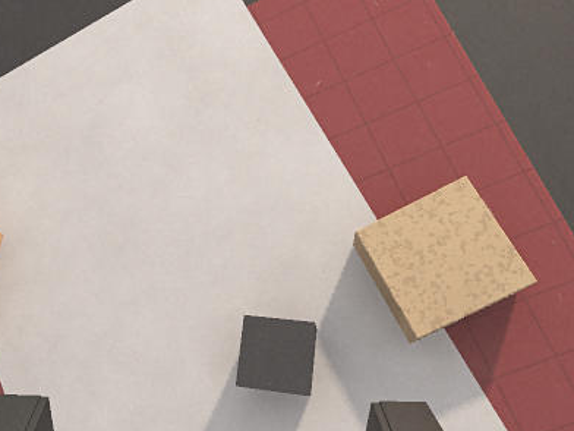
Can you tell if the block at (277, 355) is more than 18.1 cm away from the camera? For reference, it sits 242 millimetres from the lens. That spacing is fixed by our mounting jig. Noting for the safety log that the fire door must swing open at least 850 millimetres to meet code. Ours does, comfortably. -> yes
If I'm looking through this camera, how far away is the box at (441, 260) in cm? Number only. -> 25.8
